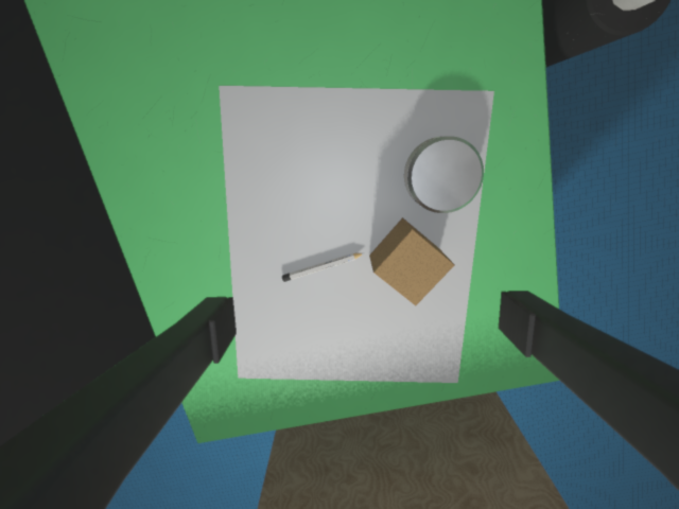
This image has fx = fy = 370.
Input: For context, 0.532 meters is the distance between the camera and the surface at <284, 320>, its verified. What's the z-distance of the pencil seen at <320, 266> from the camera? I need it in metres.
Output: 0.499
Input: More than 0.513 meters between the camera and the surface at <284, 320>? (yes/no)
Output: Yes
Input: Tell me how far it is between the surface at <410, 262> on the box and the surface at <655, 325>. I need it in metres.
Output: 1.748
